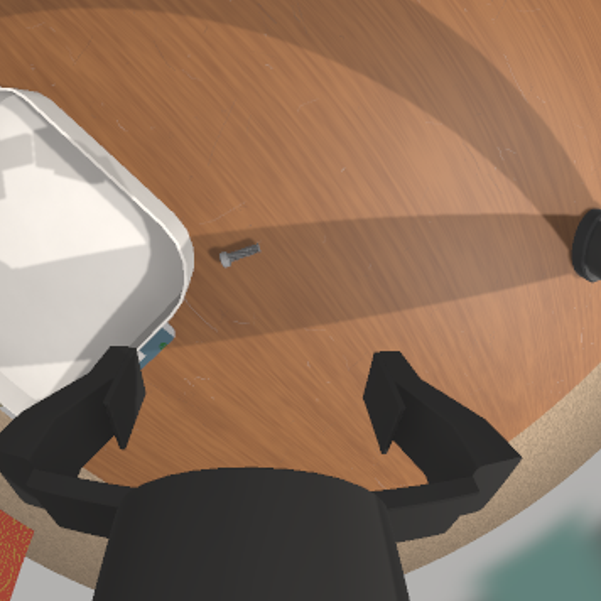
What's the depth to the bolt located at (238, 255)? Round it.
10 in.
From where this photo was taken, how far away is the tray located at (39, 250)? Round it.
9 in.
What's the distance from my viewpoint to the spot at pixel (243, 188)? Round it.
10 in.
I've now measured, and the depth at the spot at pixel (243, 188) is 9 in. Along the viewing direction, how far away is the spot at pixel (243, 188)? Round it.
9 in.
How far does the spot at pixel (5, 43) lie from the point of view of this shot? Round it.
5 in.
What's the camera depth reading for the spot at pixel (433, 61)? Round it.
8 in.
